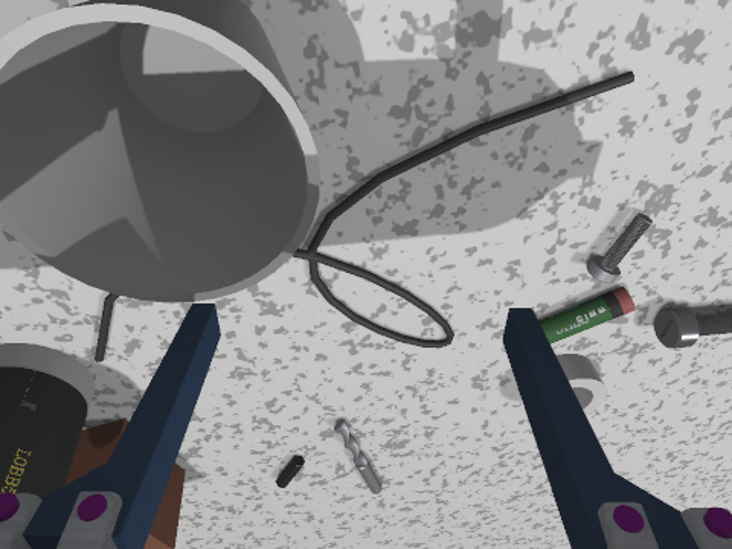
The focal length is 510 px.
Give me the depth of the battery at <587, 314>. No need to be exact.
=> Its depth is about 11 inches.
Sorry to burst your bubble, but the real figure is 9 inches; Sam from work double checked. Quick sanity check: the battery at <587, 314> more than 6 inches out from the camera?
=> yep
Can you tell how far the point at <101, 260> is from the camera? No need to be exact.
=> Depth: 4 inches.
